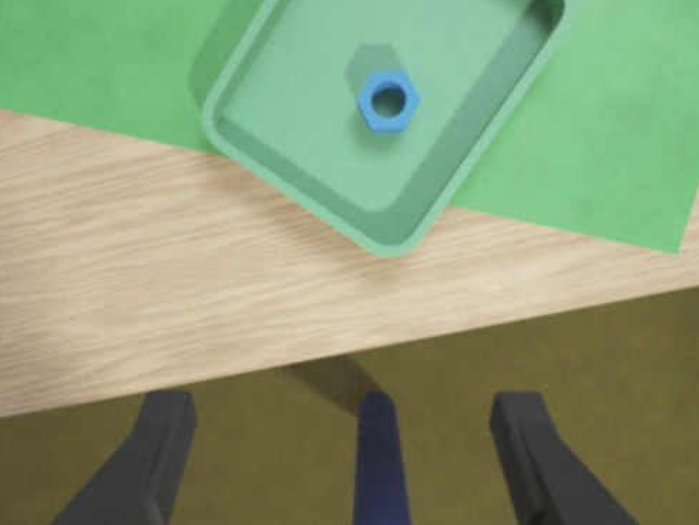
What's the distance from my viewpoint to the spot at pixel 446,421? Around 131.6 centimeters.
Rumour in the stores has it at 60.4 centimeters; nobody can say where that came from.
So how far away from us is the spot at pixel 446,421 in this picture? Around 131.6 centimeters.
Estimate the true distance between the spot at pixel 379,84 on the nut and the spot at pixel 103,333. Around 24.1 centimeters.
